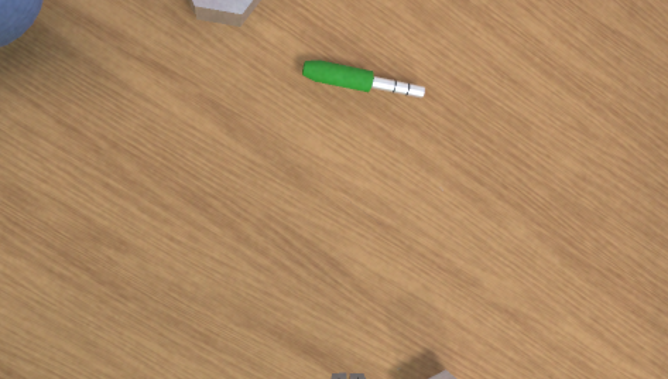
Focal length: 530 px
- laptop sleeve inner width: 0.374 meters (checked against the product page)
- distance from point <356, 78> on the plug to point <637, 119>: 0.174 meters
